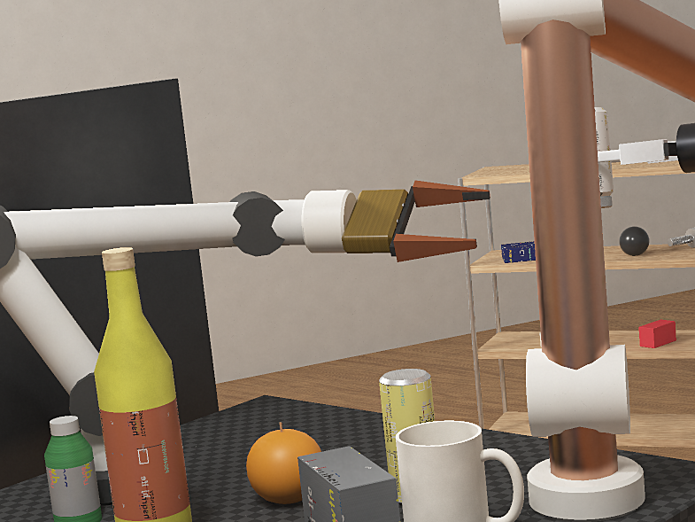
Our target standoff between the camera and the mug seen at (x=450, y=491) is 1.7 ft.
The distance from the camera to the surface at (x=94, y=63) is 15.6 ft.
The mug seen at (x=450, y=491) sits 4.2 ft from the camera.
